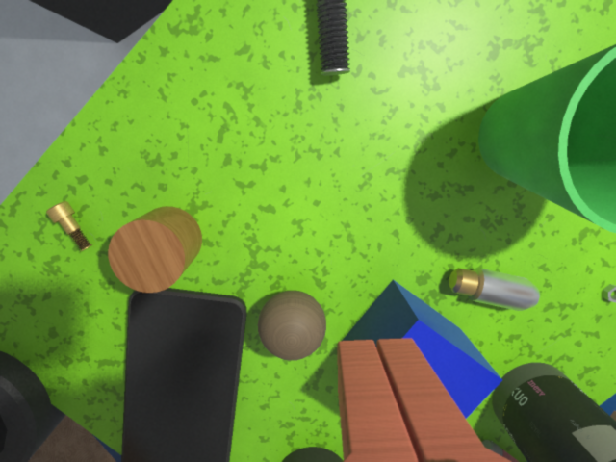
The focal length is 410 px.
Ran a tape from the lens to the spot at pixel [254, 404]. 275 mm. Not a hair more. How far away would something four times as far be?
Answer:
1100 mm
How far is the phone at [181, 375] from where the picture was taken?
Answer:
260 mm
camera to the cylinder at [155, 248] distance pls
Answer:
208 mm
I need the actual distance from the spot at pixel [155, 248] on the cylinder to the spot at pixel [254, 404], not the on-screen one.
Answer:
132 mm
